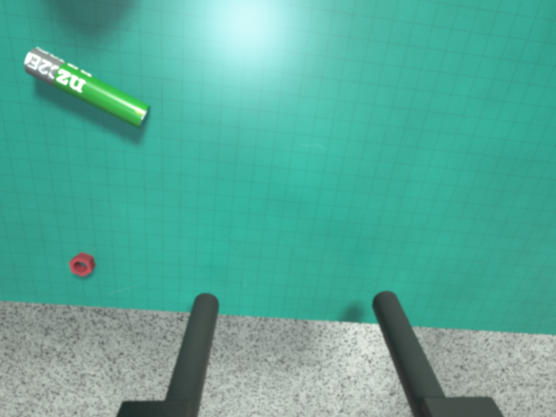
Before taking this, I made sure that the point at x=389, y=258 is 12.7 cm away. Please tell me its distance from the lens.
12.7 cm
